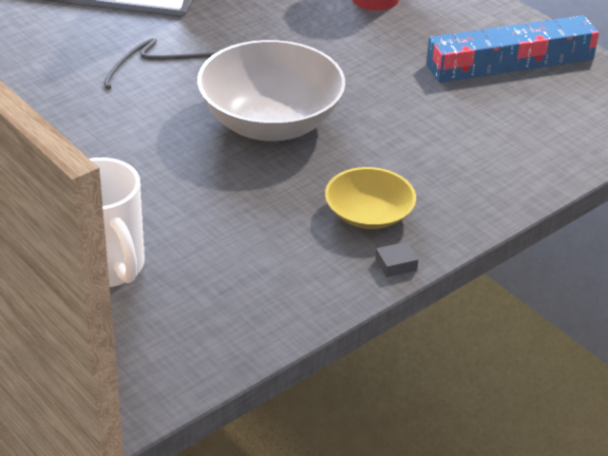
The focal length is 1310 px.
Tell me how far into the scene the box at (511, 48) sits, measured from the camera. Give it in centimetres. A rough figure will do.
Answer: I'd say 146cm.
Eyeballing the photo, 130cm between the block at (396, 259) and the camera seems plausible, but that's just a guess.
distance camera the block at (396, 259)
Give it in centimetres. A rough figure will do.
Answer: About 121cm from the camera.
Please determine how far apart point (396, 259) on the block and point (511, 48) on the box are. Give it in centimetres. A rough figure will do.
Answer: The distance is about 37cm.
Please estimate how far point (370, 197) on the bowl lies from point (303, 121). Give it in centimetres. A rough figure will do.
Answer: Estimated: 10cm.
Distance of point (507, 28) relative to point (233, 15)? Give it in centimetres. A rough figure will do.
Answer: Roughly 32cm.
